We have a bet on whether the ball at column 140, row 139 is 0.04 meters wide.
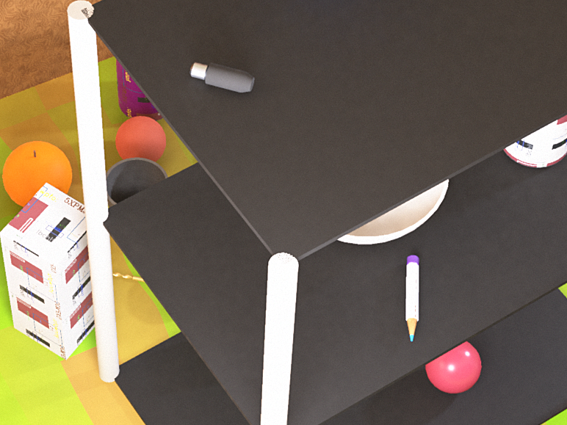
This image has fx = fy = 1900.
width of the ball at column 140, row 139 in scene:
0.05 meters
